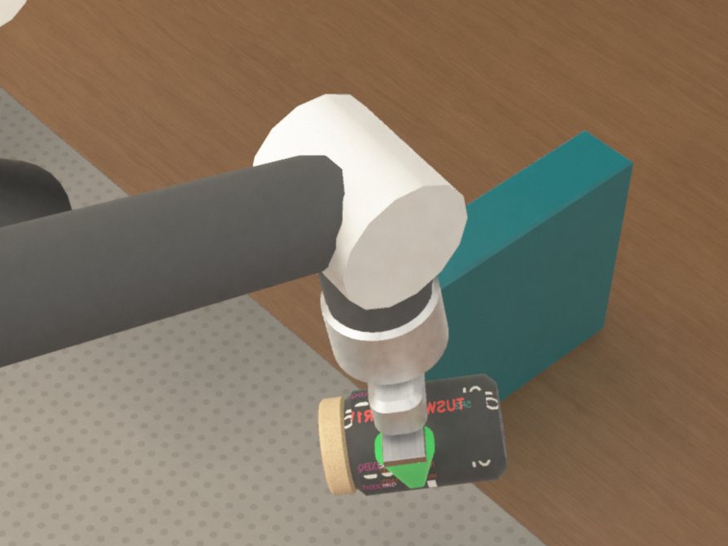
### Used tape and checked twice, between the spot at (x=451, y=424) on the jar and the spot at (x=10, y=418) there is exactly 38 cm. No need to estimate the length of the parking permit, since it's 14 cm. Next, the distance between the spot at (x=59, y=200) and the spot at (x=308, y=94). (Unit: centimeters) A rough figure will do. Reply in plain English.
It comes to 159 cm.

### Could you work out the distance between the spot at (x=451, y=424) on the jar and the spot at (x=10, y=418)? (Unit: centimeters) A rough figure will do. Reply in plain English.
It's 38 cm.

